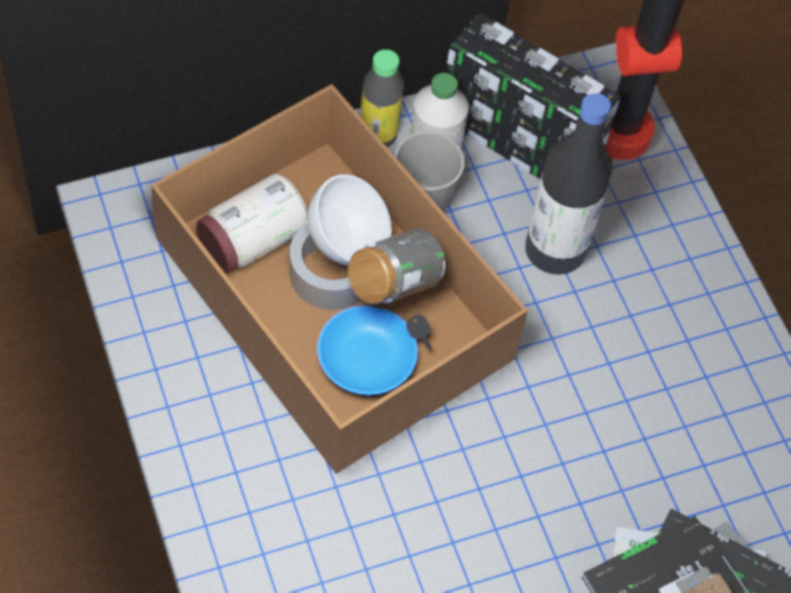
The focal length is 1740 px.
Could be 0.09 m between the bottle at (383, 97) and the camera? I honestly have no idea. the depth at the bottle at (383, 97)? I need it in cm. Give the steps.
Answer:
Real size ≈ 4.7 cm
Endpoints: (363, 96), (401, 100)
Apparent size = √((401 − 363)² + (100 − 96)²) = 38 px
Distance = focal length × real size / apparent size = 1740 × 4.7 / 38 = 215.2 cm
